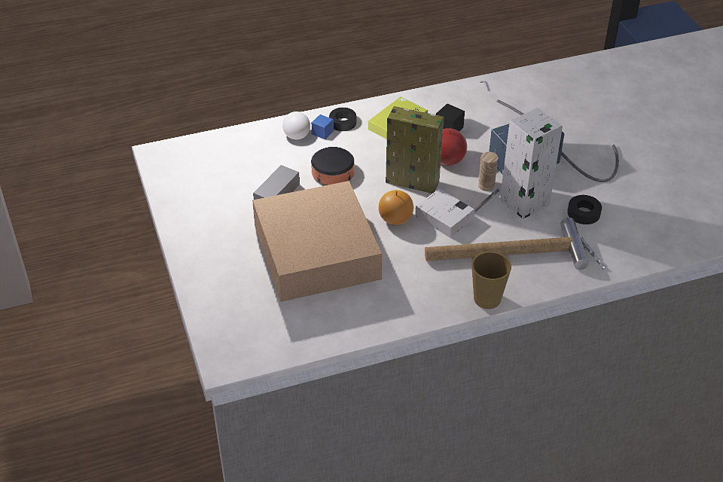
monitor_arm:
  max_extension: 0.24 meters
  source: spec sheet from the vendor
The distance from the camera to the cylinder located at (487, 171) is 2.1 meters.
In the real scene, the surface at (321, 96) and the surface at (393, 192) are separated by 1.72 meters, point to point.
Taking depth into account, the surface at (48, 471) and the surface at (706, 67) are 1.79 meters apart.
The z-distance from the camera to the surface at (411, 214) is 2.05 meters.
